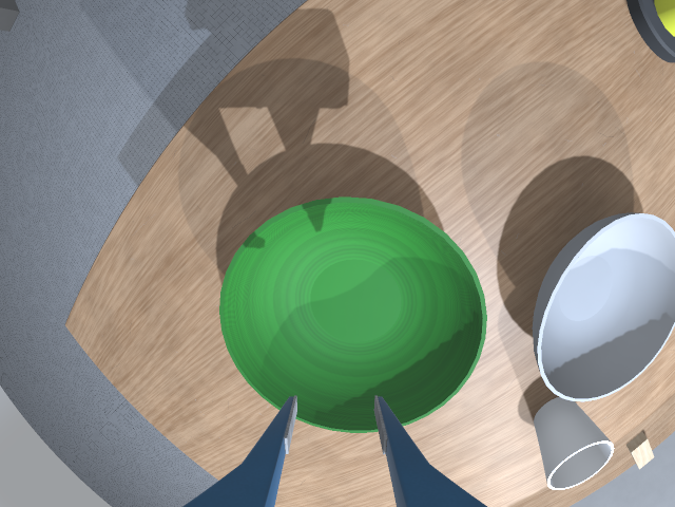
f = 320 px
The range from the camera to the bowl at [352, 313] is 25.5 cm.
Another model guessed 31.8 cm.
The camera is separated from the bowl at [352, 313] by 25.5 cm.
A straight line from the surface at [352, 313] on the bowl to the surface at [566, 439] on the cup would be 23.2 cm long.
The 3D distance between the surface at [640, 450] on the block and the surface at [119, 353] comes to 72.2 cm.
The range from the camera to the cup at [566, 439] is 20.3 cm.
